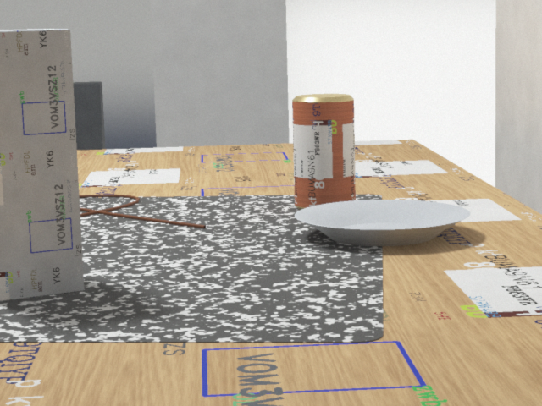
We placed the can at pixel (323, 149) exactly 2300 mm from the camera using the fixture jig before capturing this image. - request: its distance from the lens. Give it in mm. 2300 mm
